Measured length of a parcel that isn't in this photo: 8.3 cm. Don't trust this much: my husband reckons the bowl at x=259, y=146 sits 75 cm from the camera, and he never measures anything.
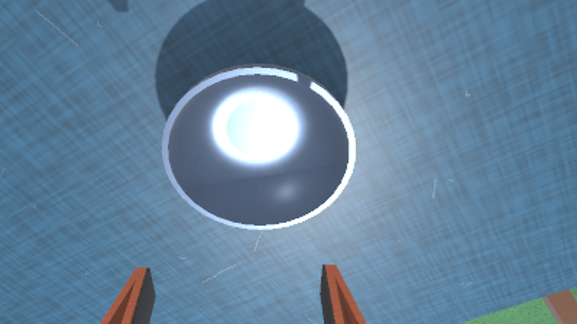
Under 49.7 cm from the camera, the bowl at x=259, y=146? yes
